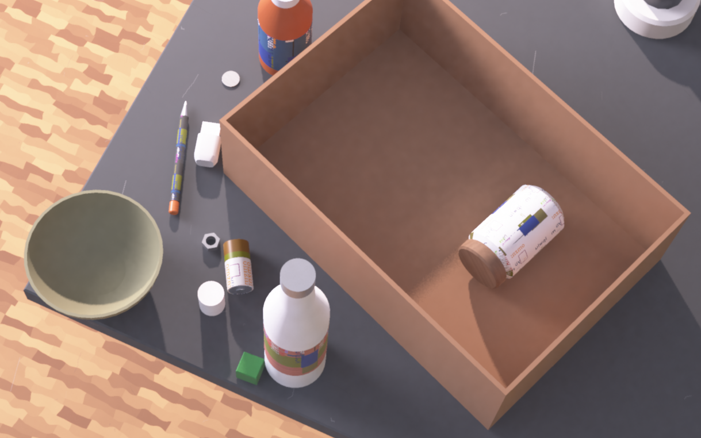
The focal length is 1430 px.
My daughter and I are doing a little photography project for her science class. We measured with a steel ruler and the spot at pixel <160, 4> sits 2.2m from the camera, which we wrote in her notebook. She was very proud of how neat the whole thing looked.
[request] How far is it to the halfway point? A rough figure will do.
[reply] 1.1m
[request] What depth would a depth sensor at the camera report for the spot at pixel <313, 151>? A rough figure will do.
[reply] 1.3m
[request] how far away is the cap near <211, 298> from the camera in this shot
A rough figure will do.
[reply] 1.2m
